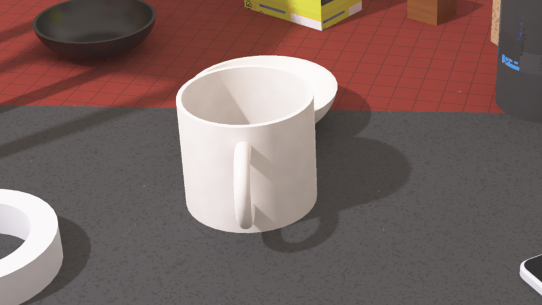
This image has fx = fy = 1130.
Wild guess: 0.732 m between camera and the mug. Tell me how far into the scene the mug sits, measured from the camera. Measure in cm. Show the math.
True size ≈ 8.7 cm
Opposite edges: (181, 154), (314, 143)
Size in the image = √((314 - 181)² + (154 - 143)²) = 133 px
Distance from the camera = focal length · true size / size in the image = 1130 · 8.7 / 133 = 73.9 cm
